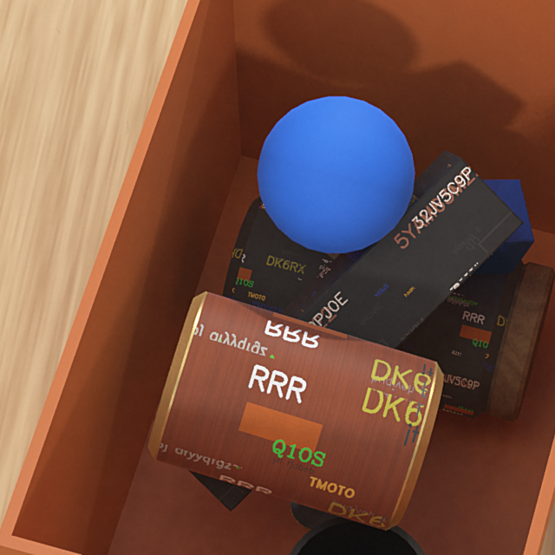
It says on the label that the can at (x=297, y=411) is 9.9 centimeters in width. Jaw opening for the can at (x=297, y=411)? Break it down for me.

True span ~ 9.9 cm (from the question)
Answer: 9.9 cm
